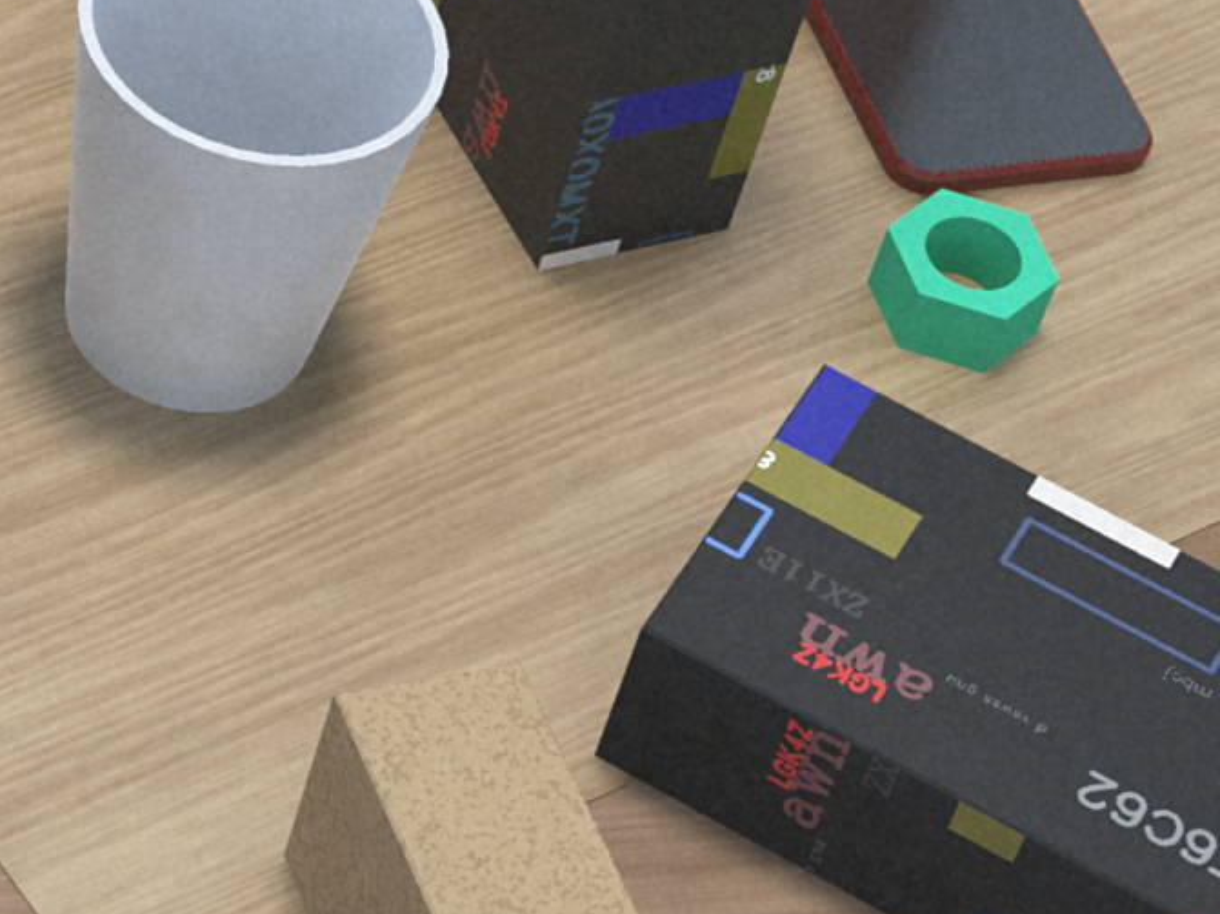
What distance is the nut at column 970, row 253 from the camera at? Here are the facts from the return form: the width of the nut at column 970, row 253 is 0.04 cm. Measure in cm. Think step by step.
0.04 cm can't be right, so I'll go by the picture.
Real size ≈ 4.3 cm
Endpoints: (877, 255), (1046, 306)
Size in pixels = √((1046 − 877)² + (306 − 255)²) = 177 px
Focal length ≈ 5740 px
Depth = focal length × real size / size in pixels = 5740 × 4.3 / 177 = 139.4 cm
